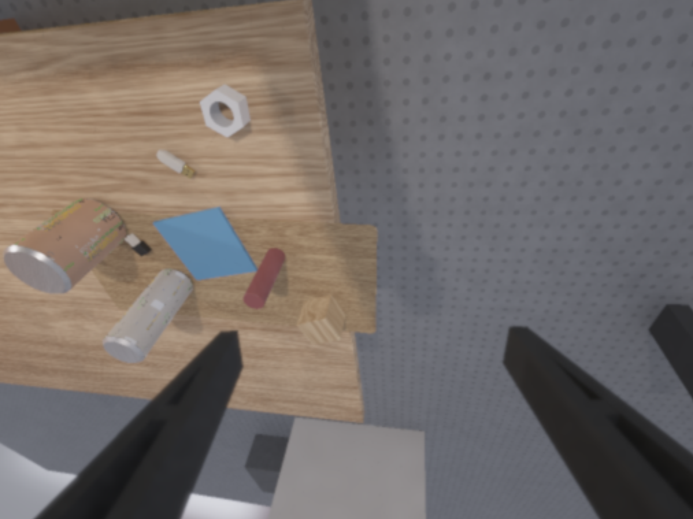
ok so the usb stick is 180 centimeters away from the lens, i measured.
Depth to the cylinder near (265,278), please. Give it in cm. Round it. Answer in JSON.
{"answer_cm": 41}
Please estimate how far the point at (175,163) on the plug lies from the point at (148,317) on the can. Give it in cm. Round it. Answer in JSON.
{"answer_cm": 20}
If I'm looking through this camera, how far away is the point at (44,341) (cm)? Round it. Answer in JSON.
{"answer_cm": 74}
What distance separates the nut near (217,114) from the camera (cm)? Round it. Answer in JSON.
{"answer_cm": 35}
